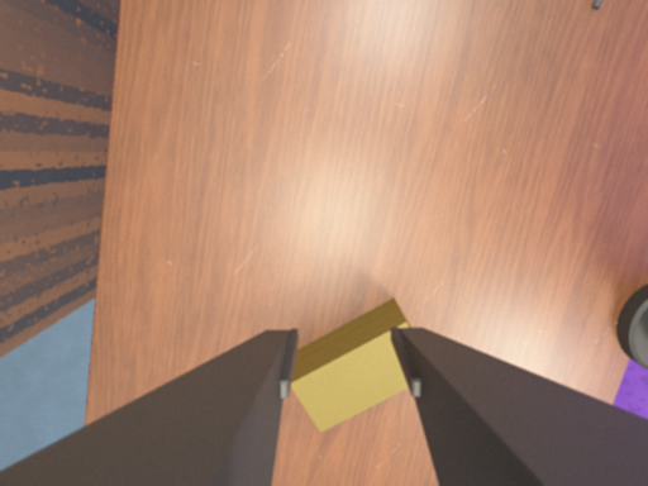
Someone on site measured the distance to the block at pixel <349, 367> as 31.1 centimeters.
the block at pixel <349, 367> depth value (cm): 31.1
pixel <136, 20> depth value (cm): 31.1
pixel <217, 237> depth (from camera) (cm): 34.5
